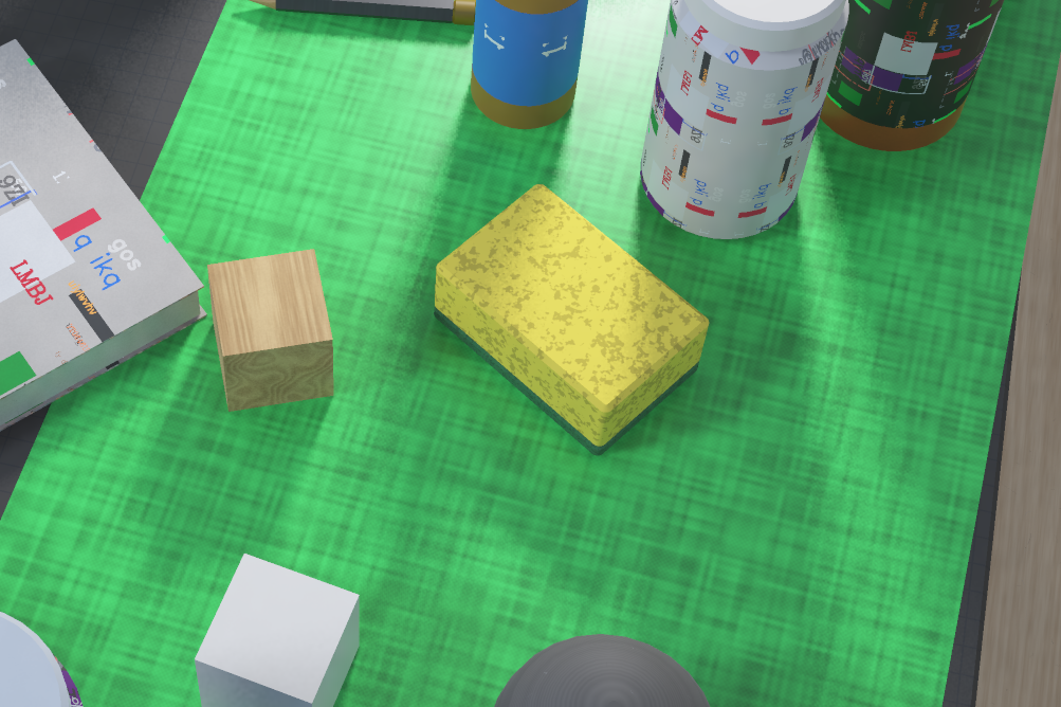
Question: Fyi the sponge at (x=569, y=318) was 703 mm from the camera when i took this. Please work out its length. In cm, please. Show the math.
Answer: Distance = 70.3 cm (as stated)
Edge pixels: (475, 234), (664, 398)
Size in pixels = sqrt((664 - 475)**2 + (398 - 234)**2) = 250 px
Focal length ~ 2220 px
Physical size = distance * size in pixels / focal length = 70.3 * 250 / 2220 = 7.9 cm
